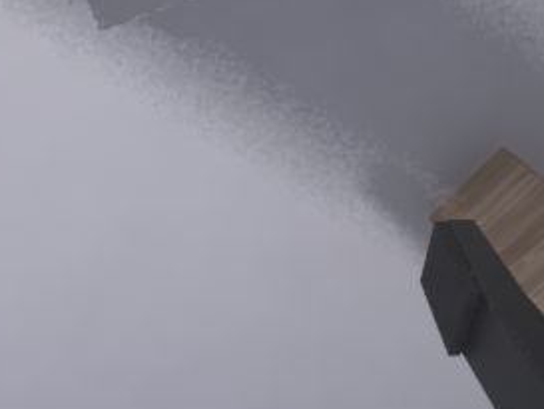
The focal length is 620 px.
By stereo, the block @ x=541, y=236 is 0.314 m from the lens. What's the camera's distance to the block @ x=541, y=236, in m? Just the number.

0.314

